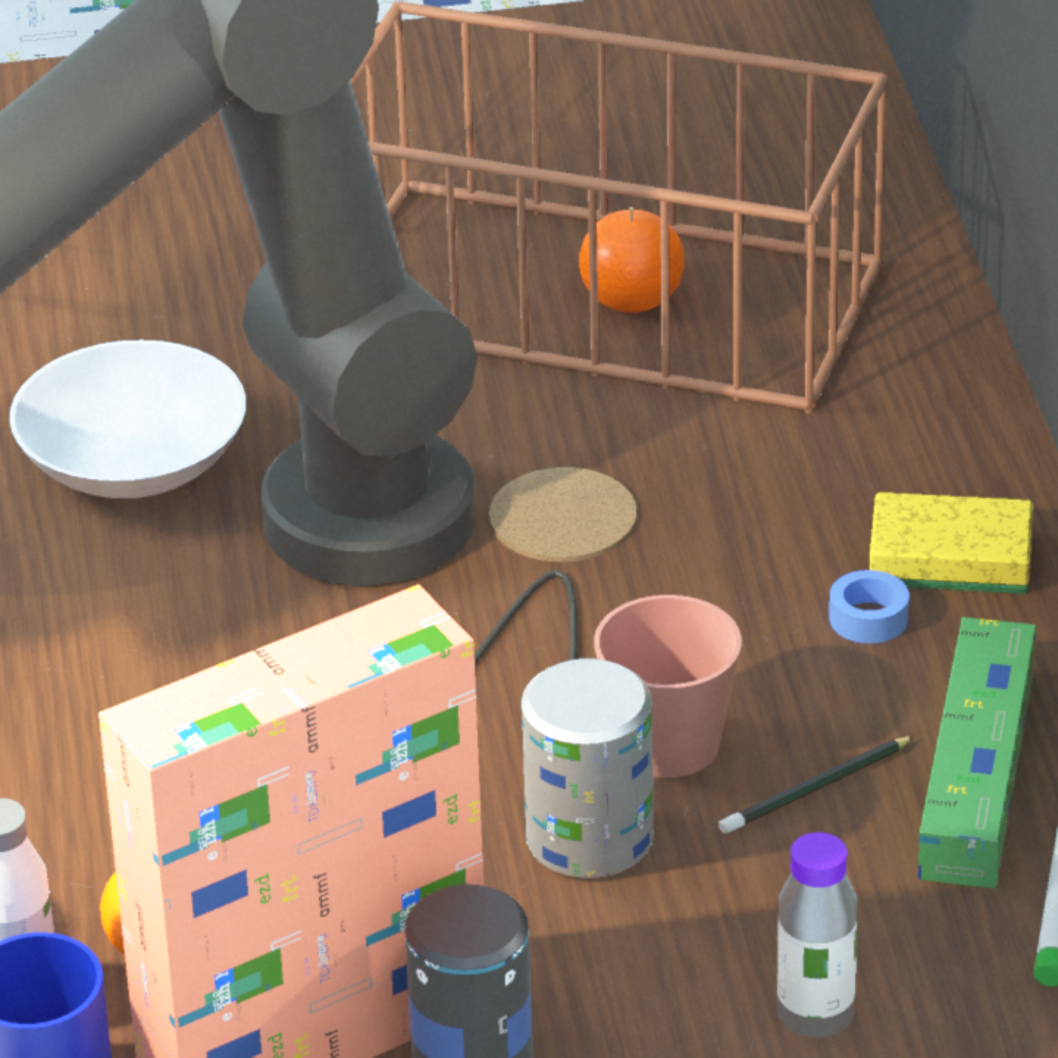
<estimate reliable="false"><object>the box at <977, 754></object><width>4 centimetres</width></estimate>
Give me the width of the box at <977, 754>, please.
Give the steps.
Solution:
Distance from the camera ≈ 261.7 cm
Endpoints: (936, 745), (1017, 759)
Apparent size = √((1017 - 936)² + (759 - 745)²) = 82 px
Focal length ≈ 4510 px
Real size = distance from the camera × apparent size / focal length = 261.7 × 82 / 4510 = 4.8 cm
